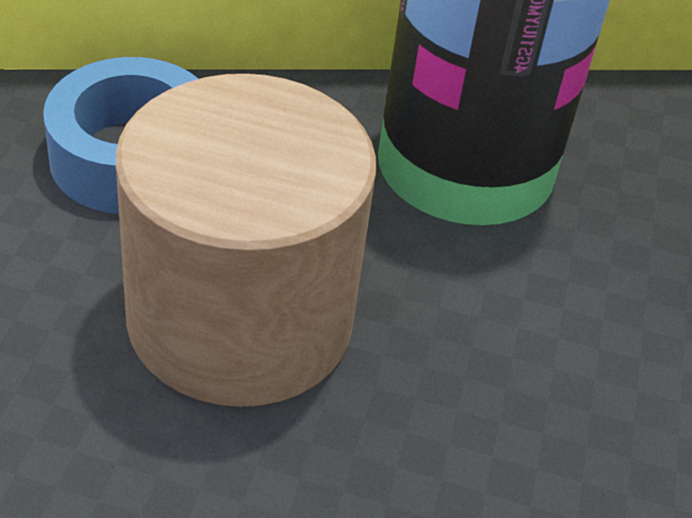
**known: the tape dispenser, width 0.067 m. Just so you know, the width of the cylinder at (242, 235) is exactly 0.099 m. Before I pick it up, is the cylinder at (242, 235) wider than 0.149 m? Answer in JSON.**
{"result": false}

